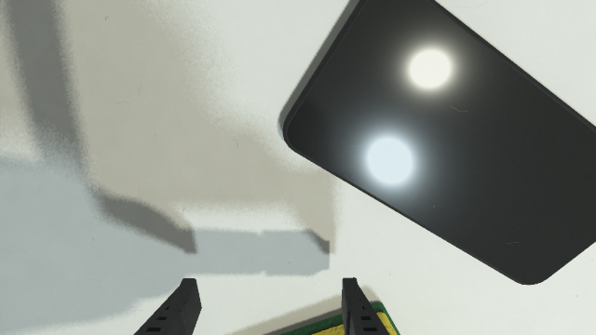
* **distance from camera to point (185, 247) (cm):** 16.9
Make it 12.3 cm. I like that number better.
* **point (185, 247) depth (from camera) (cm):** 16.9
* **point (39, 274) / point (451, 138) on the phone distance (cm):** 22.4
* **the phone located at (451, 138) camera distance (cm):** 13.1
